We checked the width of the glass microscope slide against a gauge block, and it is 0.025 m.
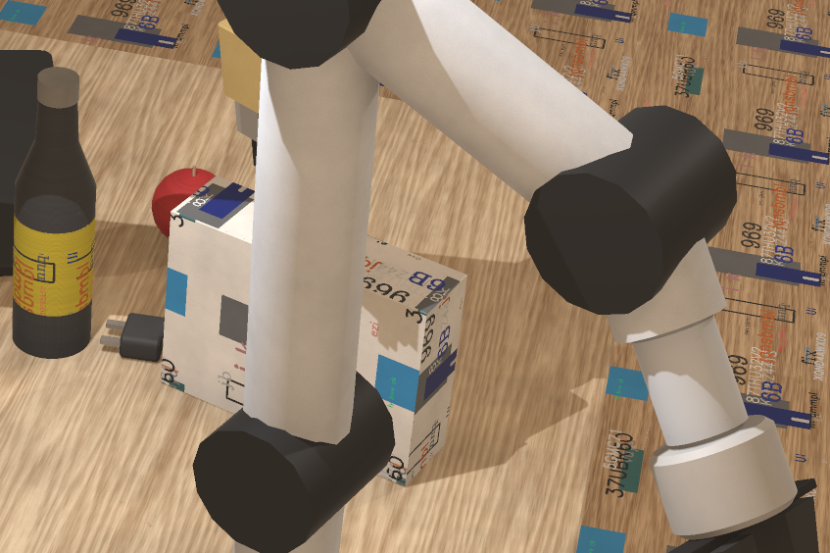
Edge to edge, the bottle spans 0.06 m.
